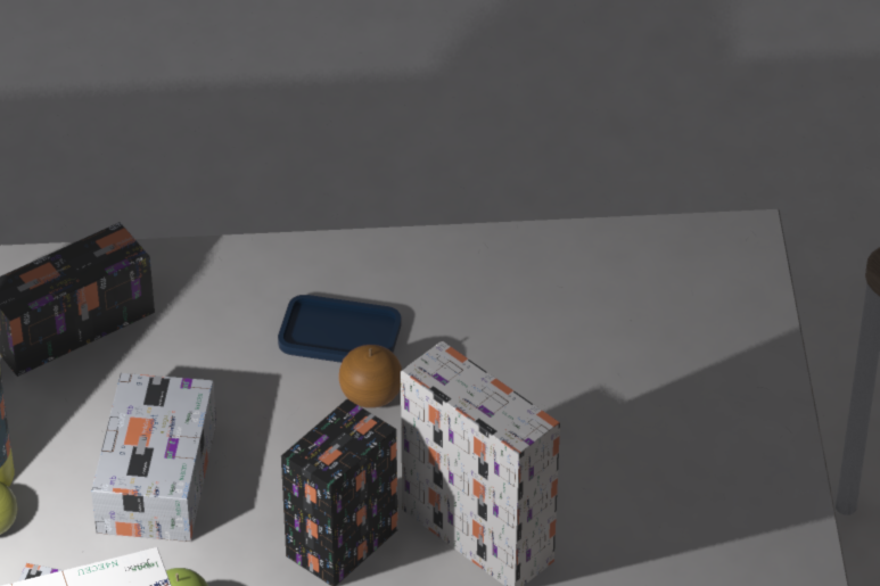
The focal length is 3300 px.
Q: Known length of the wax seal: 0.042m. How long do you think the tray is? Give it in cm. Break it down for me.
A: Distance ~ 362.4 cm
Edge pixels: (283, 322), (397, 339)
Span in pixels = sqrt((397 - 283)**2 + (339 - 322)**2) = 115 px
Physical span = distance * span in pixels / focal length = 362.4 * 115 / 3300 = 12.6 cm
